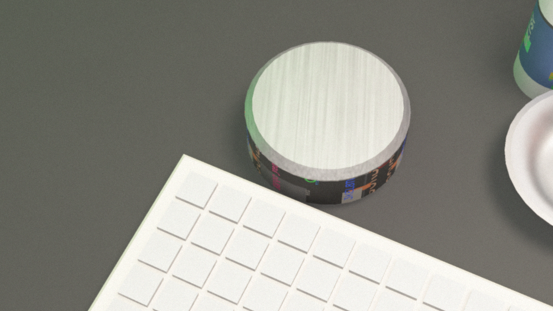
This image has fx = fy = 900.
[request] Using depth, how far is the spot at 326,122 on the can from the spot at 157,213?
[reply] 96 millimetres.
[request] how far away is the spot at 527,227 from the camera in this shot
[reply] 460 millimetres.
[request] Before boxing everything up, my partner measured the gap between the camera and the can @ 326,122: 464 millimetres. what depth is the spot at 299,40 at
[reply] 536 millimetres.
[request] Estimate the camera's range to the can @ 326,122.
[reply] 464 millimetres.
